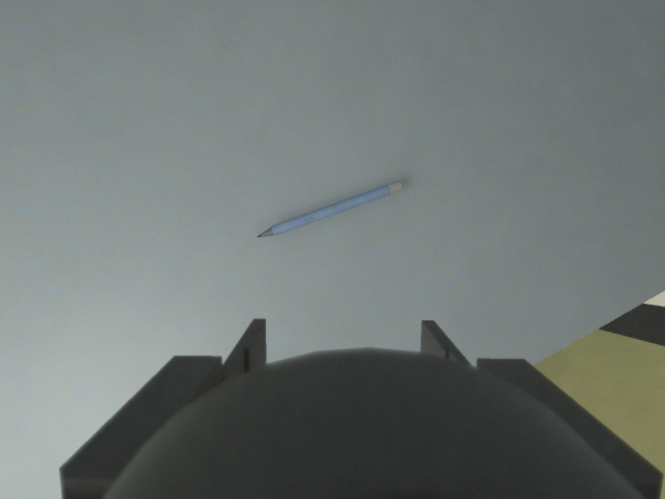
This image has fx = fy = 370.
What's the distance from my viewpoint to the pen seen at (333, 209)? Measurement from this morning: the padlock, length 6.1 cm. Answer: about 32.8 cm
